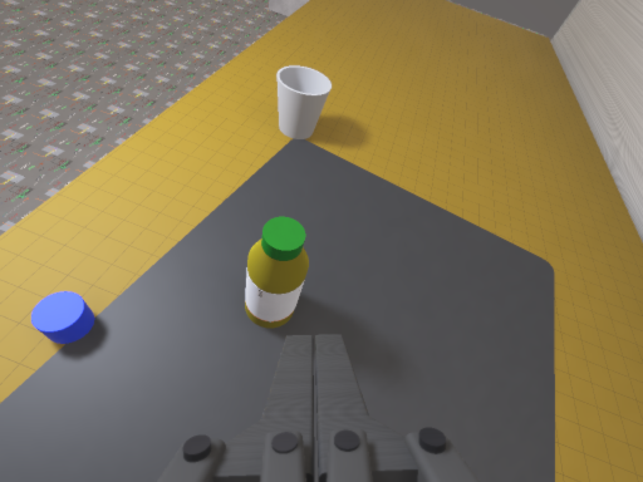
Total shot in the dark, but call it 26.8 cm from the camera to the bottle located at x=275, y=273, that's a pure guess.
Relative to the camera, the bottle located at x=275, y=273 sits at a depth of 23.2 cm.
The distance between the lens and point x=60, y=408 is 23 cm.
